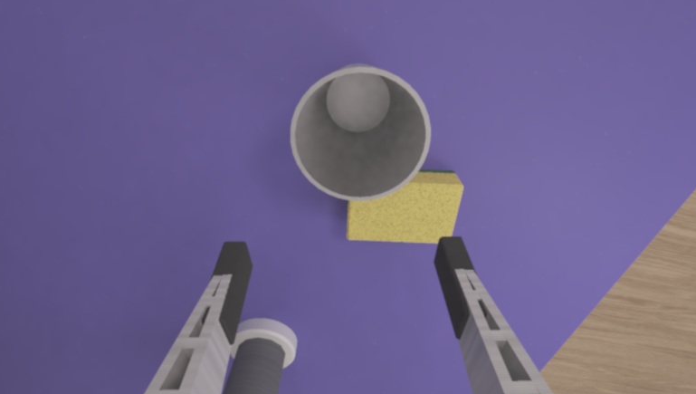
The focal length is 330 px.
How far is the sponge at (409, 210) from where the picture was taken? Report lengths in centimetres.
31.2 cm.
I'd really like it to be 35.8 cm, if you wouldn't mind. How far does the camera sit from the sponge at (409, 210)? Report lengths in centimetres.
The depth is 31.2 cm.
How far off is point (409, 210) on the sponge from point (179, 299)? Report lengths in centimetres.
roughly 31.7 cm
